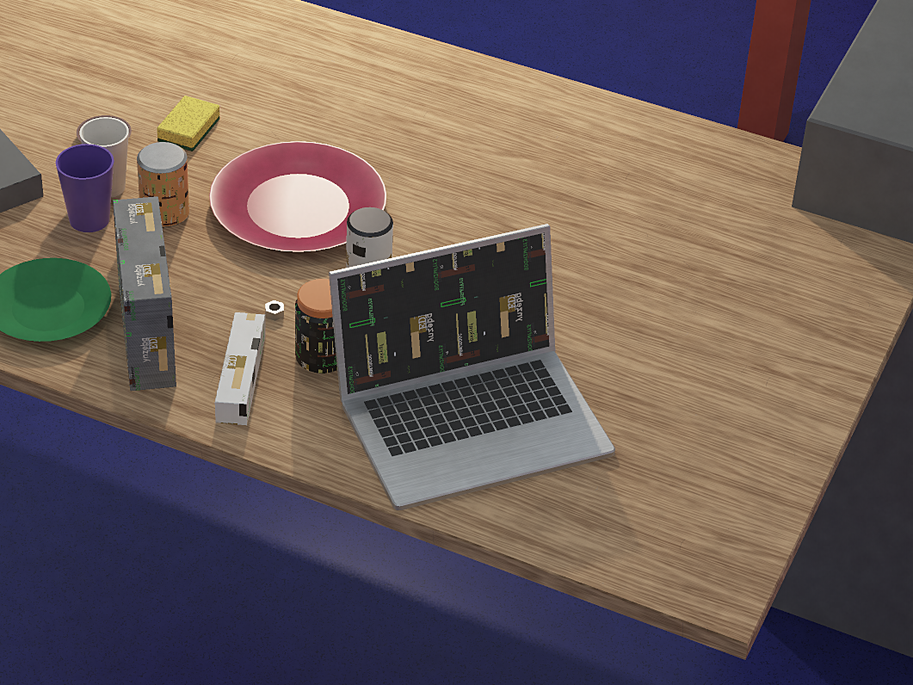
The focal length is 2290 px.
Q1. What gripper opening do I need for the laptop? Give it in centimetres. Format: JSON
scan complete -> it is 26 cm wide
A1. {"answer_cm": 26}

